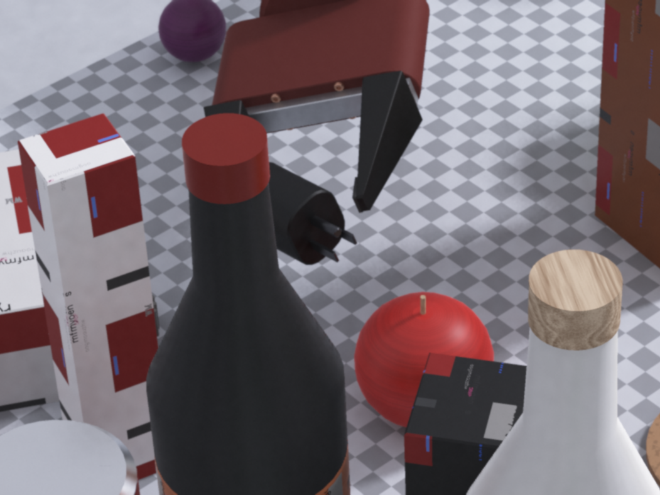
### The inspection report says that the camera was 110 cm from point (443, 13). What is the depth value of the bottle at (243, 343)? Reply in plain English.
Relative to the camera, the bottle at (243, 343) sits at a depth of 66.2 cm.

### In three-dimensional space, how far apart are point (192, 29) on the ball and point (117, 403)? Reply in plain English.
A string stretched from point (192, 29) on the ball to point (117, 403) would measure 26.8 cm.

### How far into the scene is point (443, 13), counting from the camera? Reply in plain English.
The distance between the lens and point (443, 13) is 110 cm.

